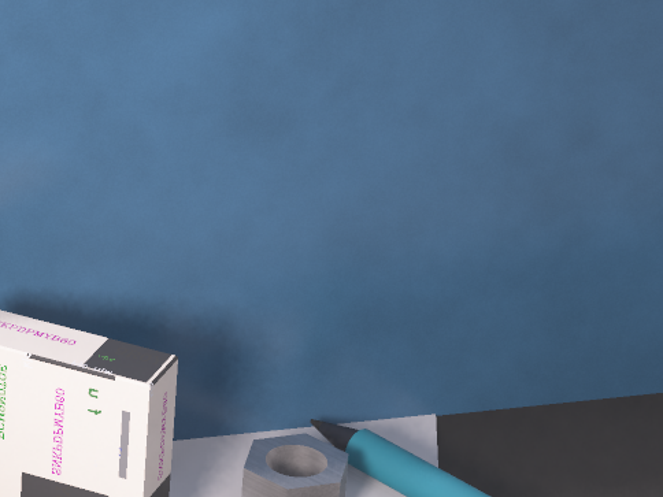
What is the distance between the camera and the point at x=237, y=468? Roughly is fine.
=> Approximately 1.4m.
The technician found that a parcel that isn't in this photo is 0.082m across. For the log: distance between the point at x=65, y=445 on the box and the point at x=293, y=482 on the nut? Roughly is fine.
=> It comes to 0.1m.
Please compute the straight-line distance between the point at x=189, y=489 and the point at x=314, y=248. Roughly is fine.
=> It's about 0.1m.
